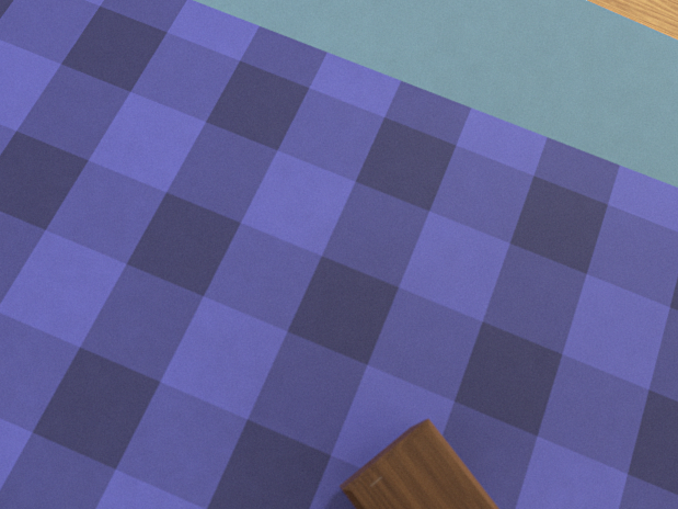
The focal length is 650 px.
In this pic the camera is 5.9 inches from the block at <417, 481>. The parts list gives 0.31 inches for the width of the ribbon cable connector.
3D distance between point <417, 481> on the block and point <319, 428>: 1.8 inches
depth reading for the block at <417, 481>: 5.9 inches
